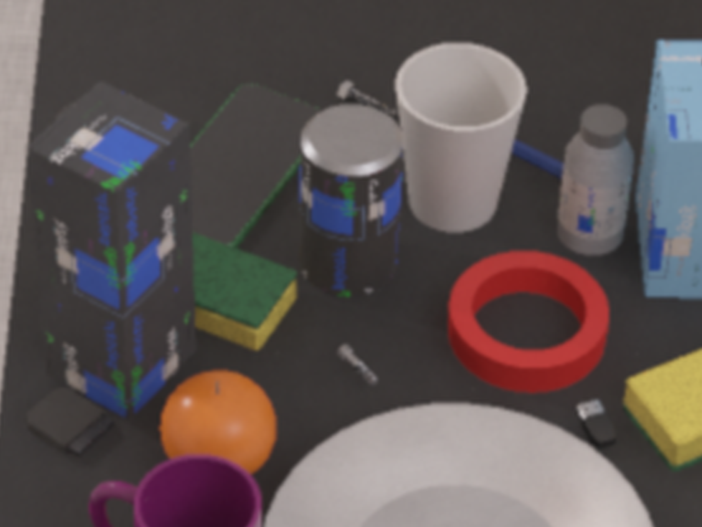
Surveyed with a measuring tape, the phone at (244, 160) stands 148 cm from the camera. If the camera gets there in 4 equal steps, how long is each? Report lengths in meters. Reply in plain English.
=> That would be 0.37 m.
